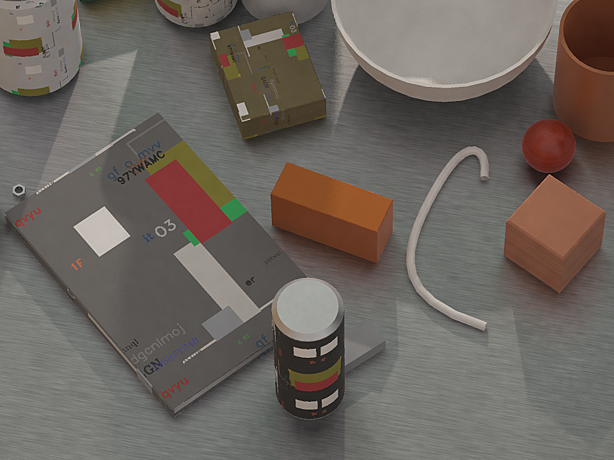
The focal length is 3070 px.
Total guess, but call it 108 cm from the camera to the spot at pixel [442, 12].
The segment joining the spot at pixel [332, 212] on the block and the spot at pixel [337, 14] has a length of 17 cm.
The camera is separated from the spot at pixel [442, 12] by 252 cm.
